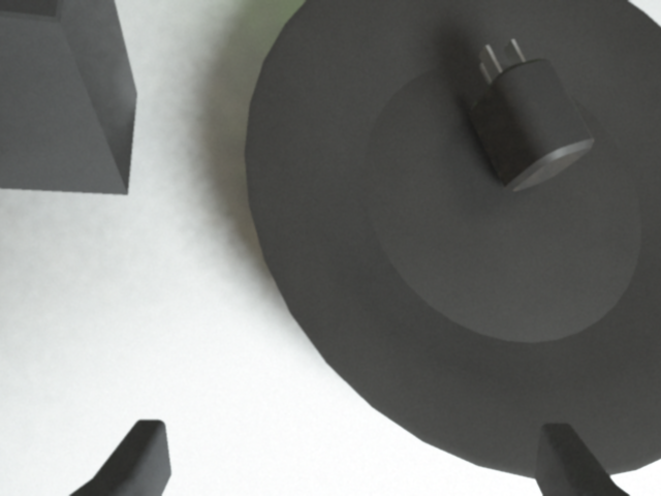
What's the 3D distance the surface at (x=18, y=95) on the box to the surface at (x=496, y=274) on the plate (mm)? About 172 millimetres.
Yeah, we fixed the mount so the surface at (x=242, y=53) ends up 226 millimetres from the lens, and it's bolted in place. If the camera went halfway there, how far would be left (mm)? 113 millimetres.
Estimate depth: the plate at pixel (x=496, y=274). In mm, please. About 214 millimetres.
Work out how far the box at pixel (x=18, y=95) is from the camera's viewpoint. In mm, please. About 136 millimetres.
